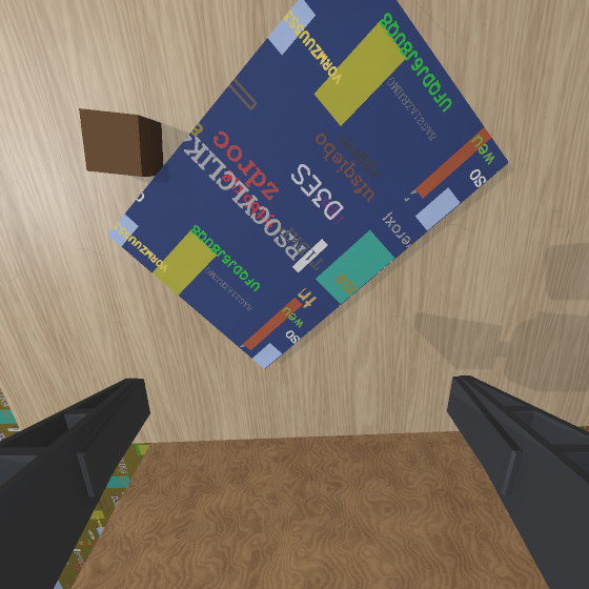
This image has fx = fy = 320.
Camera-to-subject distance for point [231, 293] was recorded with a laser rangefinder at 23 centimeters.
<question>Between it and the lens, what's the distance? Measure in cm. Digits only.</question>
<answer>23</answer>
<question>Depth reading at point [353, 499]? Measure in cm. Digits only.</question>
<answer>44.1</answer>
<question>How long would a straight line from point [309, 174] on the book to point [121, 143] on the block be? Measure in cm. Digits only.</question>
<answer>10.9</answer>
